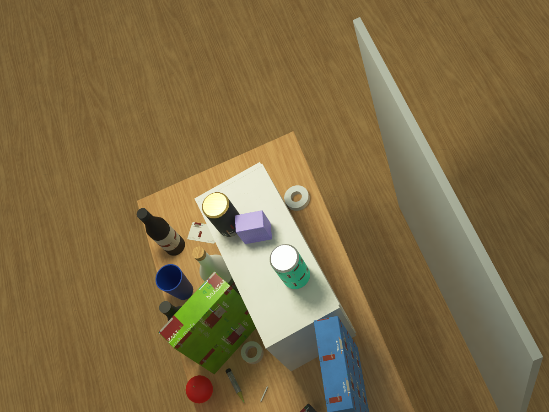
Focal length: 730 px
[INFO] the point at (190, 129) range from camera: 324 centimetres
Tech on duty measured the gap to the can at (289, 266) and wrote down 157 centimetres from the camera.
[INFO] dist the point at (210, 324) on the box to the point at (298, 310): 22 centimetres
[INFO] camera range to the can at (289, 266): 157 centimetres
